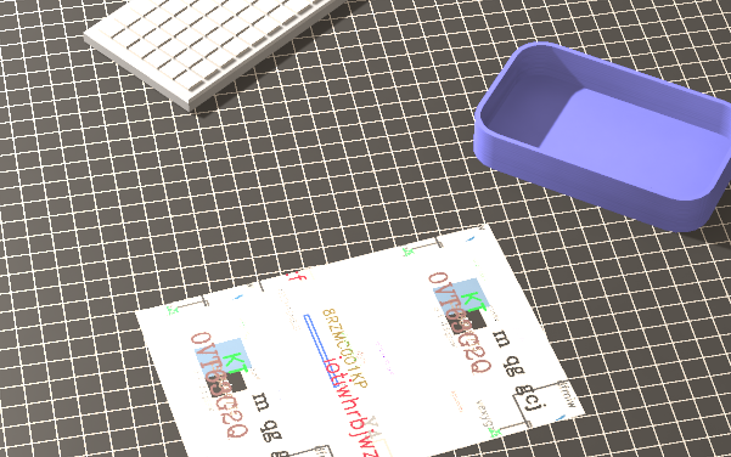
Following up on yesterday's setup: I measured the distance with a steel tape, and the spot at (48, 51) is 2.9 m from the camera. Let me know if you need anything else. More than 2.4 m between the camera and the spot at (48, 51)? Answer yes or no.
Yes.
